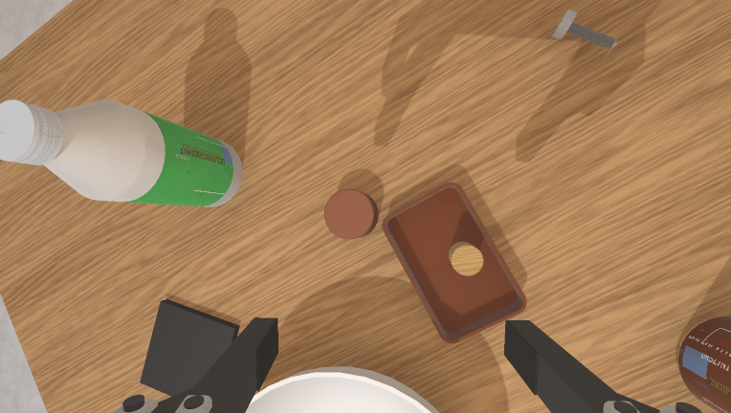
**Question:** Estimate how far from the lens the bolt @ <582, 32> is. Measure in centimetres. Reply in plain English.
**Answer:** It's 25.3 cm away.

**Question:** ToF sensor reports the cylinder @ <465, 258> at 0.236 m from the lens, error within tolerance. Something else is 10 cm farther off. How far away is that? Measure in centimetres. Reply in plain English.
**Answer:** That would be 33.6 cm.

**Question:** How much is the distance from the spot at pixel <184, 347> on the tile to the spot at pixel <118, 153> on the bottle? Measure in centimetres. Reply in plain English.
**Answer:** It comes to 19.5 cm.

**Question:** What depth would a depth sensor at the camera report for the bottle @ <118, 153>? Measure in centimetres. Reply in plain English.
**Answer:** It's 19.5 cm away.

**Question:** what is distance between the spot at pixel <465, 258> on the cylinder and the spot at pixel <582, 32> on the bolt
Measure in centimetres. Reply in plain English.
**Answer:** Straight line: 18.7 cm.

